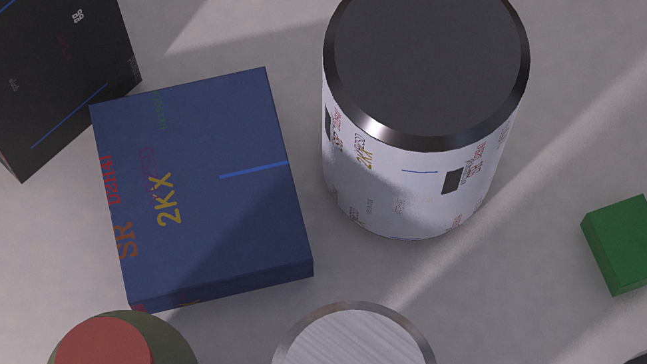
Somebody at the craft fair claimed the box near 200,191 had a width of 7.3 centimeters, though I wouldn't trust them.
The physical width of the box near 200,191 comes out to 7.6 centimeters.
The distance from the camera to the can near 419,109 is 43.7 centimeters.
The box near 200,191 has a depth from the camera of 51.7 centimeters.
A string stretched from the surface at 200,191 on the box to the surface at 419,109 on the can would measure 11.9 centimeters.
